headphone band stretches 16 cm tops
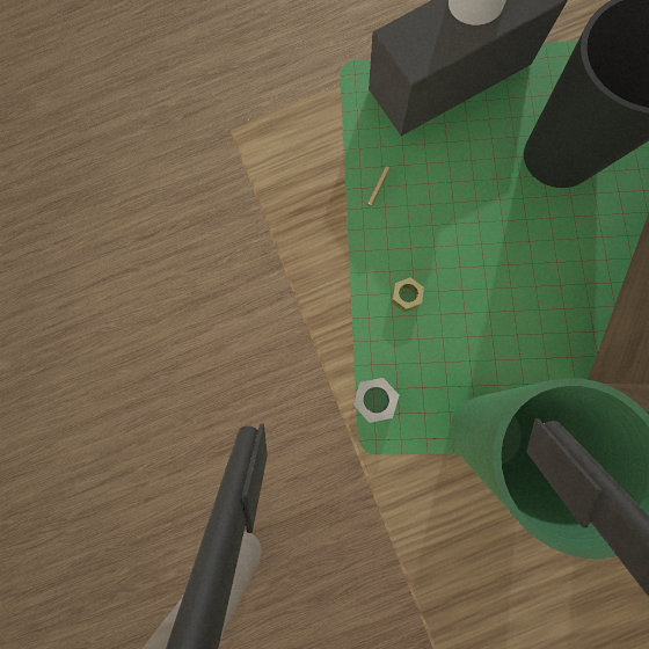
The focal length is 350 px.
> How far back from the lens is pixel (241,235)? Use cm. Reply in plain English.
The z-distance from the camera to pixel (241,235) is 93.9 cm.
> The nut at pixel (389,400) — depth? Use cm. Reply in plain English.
In camera coordinates, the nut at pixel (389,400) has a depth of 22.1 cm.
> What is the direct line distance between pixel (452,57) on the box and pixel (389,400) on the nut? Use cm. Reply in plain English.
Going straight from pixel (452,57) on the box to pixel (389,400) on the nut covers 22 cm.
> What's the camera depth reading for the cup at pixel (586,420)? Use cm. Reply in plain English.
In camera coordinates, the cup at pixel (586,420) has a depth of 16.4 cm.
